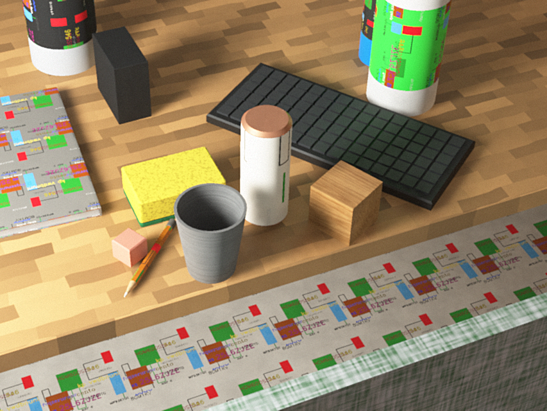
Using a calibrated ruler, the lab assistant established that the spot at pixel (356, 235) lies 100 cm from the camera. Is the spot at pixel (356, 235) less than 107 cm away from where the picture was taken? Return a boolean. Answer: True
